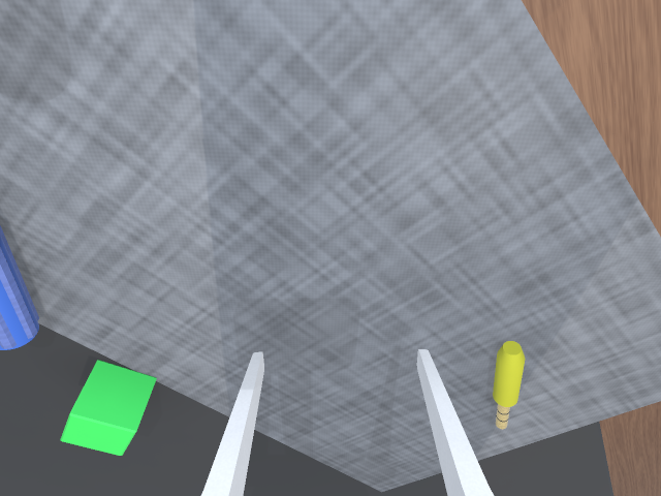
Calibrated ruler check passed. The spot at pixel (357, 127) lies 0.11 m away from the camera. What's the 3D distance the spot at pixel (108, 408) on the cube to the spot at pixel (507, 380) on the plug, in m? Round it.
0.15
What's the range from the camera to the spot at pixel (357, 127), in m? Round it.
0.11
